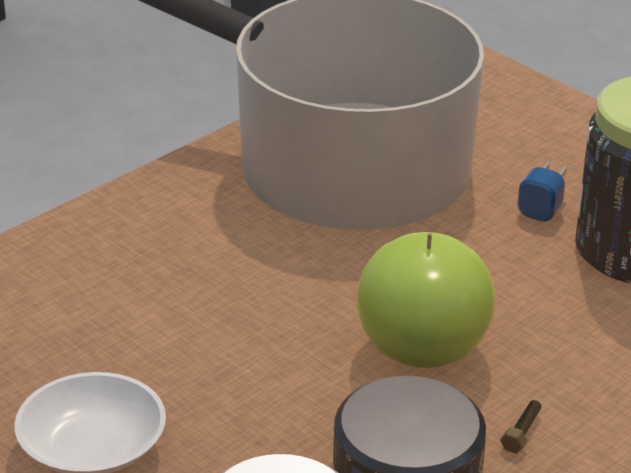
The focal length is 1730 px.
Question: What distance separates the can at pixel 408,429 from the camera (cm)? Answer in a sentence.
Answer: The depth is 95.6 centimeters.

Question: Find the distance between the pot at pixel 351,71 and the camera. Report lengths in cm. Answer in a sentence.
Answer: That's 129 centimeters.

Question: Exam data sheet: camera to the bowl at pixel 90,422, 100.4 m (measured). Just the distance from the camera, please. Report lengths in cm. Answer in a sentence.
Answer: Roughly 100.4 centimeters. The 100.4 m figure must have the wrong number or unit.

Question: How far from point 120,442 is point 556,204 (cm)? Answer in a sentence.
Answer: They're about 36 centimeters apart.

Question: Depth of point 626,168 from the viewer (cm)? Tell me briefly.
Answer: Estimated at 107.6 centimeters.

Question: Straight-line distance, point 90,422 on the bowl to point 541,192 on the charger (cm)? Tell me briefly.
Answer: roughly 35.6 centimeters

